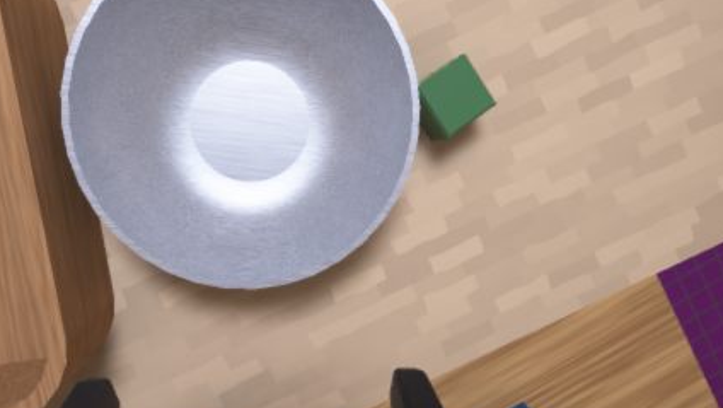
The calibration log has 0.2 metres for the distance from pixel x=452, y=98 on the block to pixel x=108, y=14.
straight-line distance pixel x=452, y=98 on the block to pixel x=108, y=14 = 0.2 metres
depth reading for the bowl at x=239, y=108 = 0.312 metres
